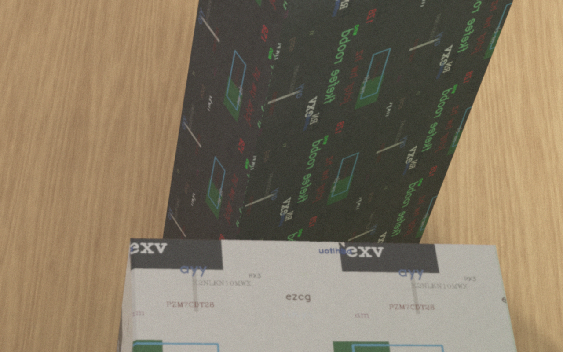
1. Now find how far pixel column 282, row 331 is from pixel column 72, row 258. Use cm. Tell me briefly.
21.8 cm or so.
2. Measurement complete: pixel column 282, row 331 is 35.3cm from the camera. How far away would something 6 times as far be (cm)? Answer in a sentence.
It works out to 211.8 cm.
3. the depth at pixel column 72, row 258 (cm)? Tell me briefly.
Depth: 55.7 cm.
